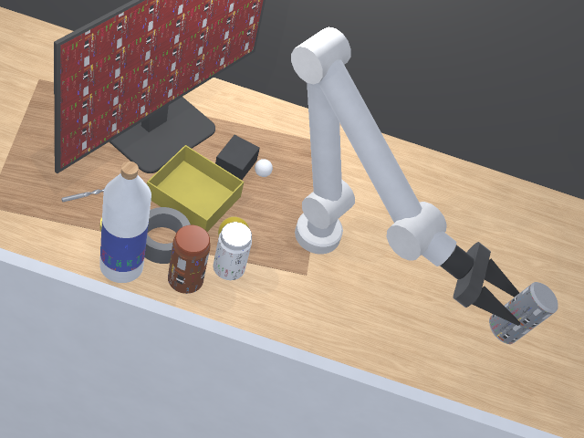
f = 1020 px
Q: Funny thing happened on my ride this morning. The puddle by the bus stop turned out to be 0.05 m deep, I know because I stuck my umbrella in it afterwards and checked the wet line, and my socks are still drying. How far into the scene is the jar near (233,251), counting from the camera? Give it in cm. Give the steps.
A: Real size ~ 6.3 cm
Edge pixels: (217, 247), (248, 255)
Size in the image = sqrt((248 - 217)**2 + (255 - 247)**2) = 32 px
Depth = focal length * real size / size in the image = 1020 * 6.3 / 32 = 200.8 cm
